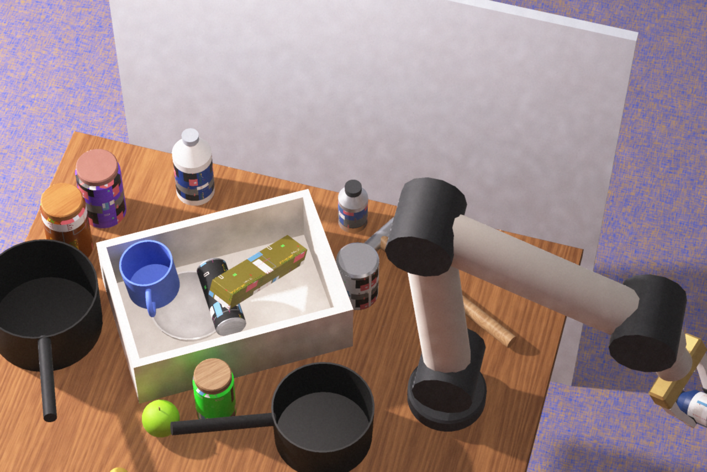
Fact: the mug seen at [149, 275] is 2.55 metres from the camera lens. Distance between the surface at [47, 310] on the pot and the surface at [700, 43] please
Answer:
1.56 metres
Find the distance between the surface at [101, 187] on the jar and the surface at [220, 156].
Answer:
0.46 metres
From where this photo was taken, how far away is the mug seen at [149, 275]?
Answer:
2.55 metres
